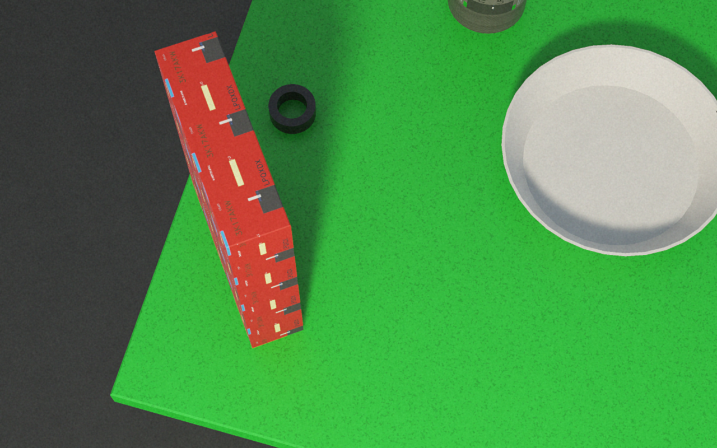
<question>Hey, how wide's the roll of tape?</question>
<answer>Approx. 49 millimetres</answer>
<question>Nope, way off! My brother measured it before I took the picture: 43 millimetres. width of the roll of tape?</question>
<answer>43 millimetres</answer>
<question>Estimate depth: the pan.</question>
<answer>Approx. 1202 millimetres</answer>
